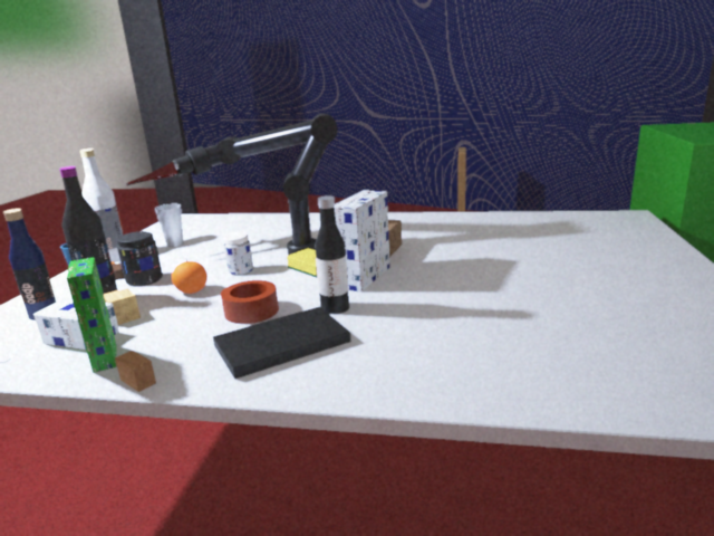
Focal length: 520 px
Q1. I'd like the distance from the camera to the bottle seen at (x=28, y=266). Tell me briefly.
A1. Looks like 1.061 m.

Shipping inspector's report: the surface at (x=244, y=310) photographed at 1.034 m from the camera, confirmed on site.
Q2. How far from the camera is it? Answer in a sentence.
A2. The camera is 1.034 m from the surface at (x=244, y=310).

